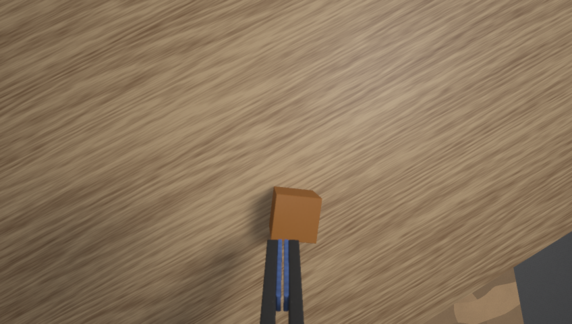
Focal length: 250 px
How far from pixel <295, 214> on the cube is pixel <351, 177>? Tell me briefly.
approx 0.054 metres
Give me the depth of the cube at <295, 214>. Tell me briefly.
Somewhere near 0.143 metres.
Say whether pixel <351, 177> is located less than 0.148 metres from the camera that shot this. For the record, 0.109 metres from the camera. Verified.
yes
